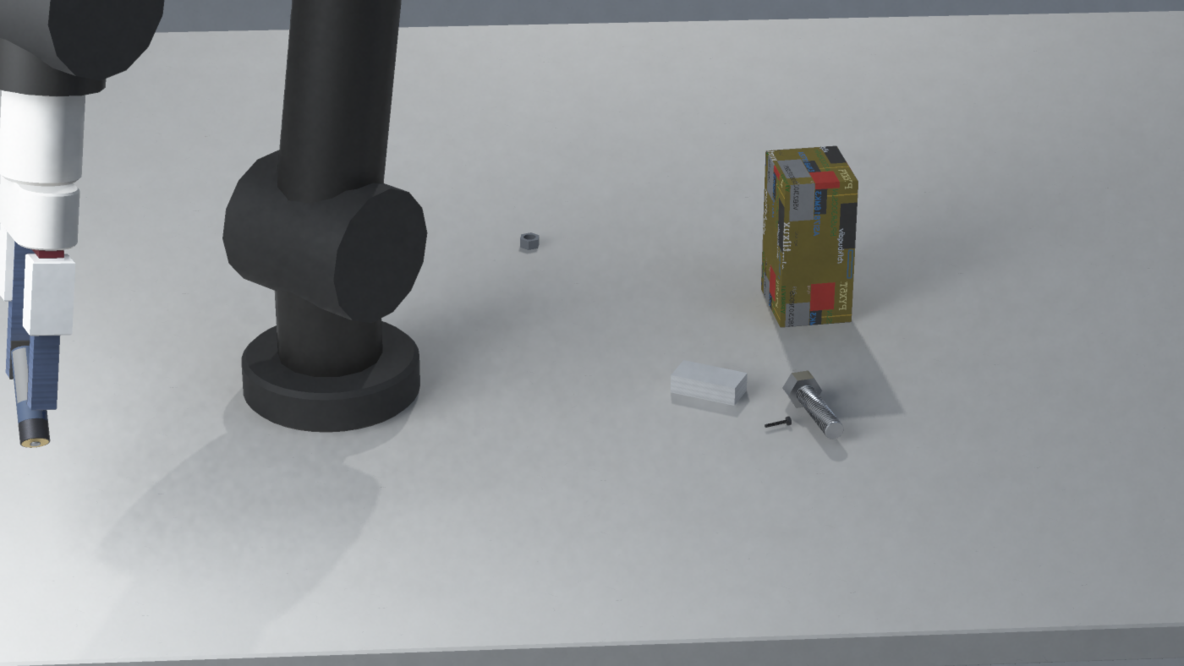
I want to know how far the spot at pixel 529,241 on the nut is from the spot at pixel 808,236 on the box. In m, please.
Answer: 0.28 m
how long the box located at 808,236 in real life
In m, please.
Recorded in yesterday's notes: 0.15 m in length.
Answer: 0.15 m
